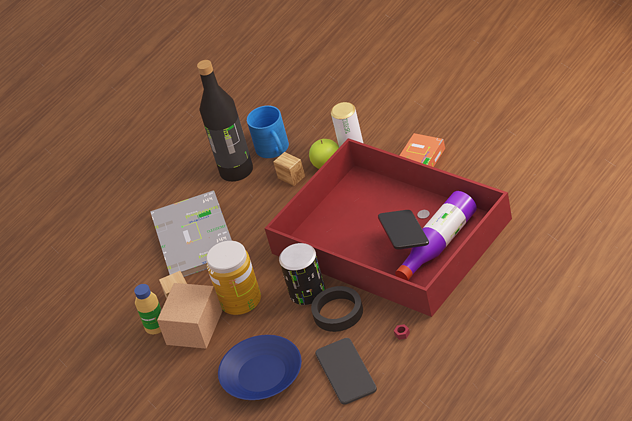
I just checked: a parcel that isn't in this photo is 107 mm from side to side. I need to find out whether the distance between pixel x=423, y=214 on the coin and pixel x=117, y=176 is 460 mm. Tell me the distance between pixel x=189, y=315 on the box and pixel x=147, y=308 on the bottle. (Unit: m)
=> 0.09 m
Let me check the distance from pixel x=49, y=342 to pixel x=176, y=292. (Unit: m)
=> 0.29 m
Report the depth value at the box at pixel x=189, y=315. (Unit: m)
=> 3.33 m
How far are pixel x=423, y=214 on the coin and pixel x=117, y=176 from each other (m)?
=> 0.73 m
